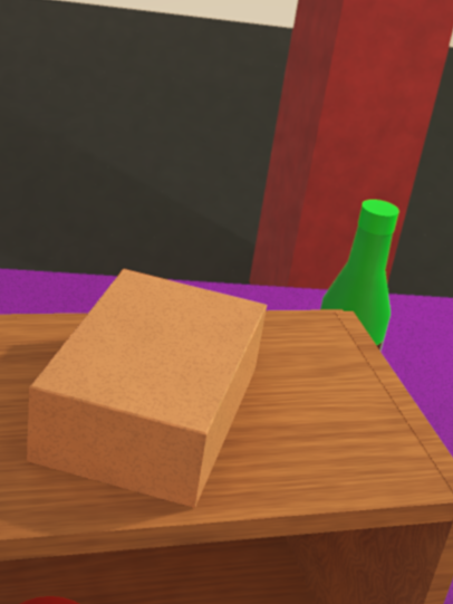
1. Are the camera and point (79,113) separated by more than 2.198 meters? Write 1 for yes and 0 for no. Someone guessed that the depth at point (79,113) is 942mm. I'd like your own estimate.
1
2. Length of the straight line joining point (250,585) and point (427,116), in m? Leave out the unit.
1.496
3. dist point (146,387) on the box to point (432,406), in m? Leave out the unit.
0.556
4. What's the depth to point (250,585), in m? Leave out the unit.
0.7
